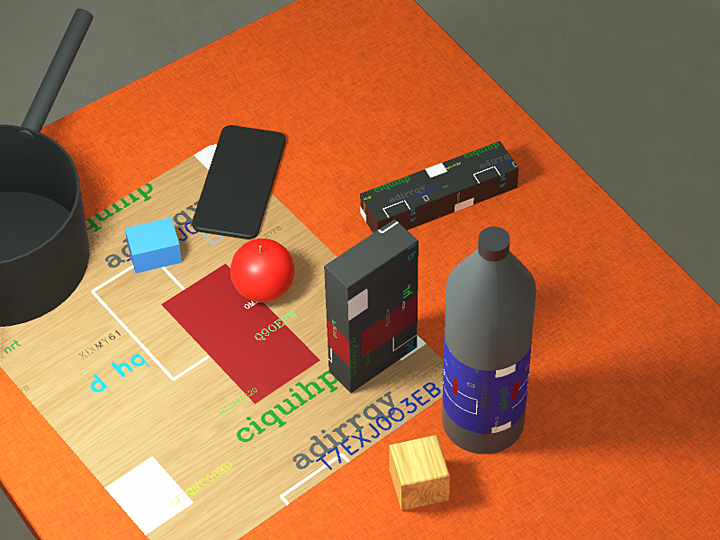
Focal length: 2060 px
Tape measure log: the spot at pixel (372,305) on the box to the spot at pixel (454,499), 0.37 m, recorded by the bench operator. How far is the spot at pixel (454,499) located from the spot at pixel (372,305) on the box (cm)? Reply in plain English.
In the real scene, the spot at pixel (372,305) on the box and the spot at pixel (454,499) are separated by 37 centimeters, point to point.

